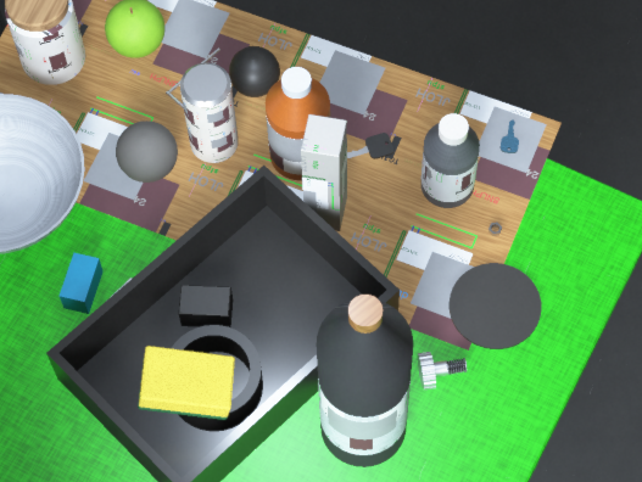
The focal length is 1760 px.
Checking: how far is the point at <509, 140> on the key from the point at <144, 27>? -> 0.42 m.
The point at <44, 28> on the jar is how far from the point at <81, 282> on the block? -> 0.27 m.
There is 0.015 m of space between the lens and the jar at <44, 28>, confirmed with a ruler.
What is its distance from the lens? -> It looks closer to 1.87 m, so I'd double-check that 0.015 m.
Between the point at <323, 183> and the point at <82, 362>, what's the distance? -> 0.31 m.
